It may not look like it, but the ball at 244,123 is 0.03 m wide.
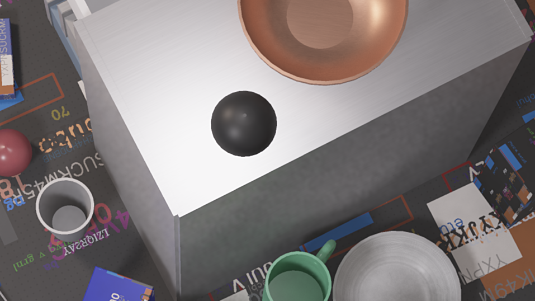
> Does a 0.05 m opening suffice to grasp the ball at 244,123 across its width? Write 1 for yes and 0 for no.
1
